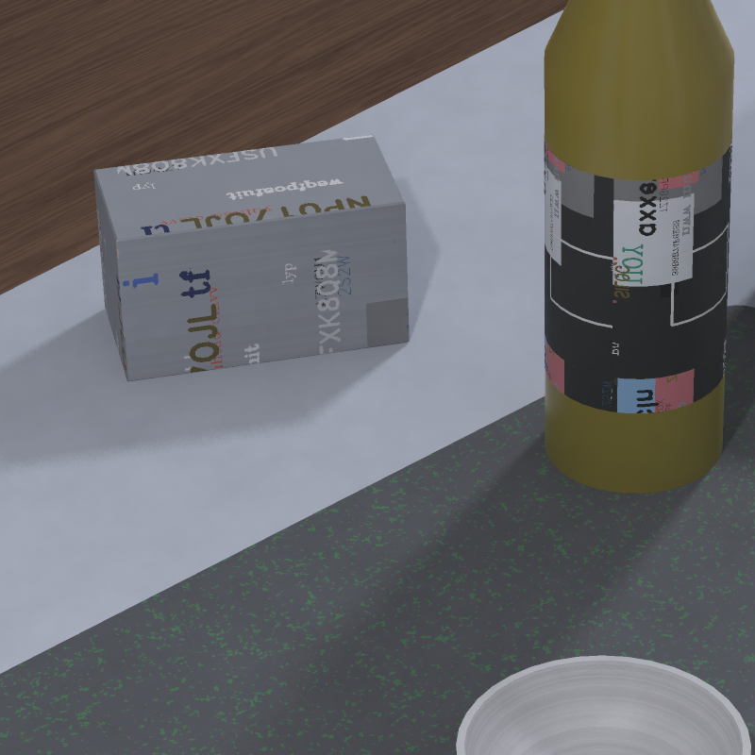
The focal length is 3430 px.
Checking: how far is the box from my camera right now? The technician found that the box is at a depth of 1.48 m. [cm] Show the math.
Depth = 148.0 cm (given)
Answer: 148.0 cm
